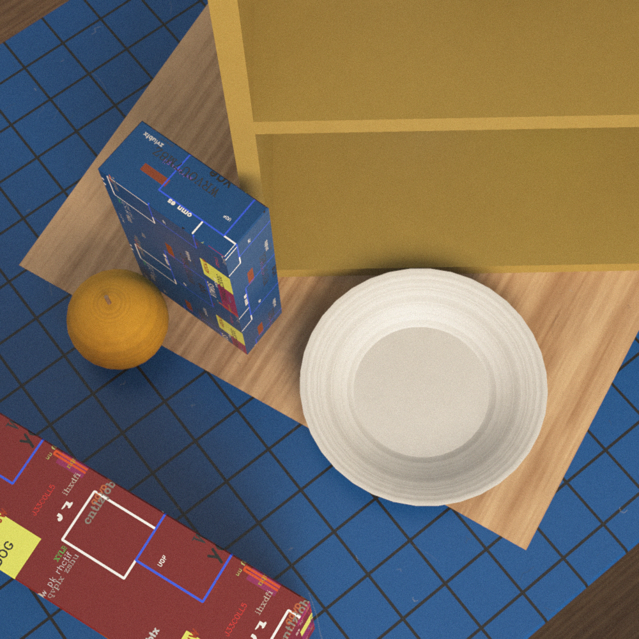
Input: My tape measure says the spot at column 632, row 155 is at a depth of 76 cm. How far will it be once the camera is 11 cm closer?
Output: 65 cm
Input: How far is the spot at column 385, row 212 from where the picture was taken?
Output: 74.8 cm
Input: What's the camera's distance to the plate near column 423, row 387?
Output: 71.4 cm
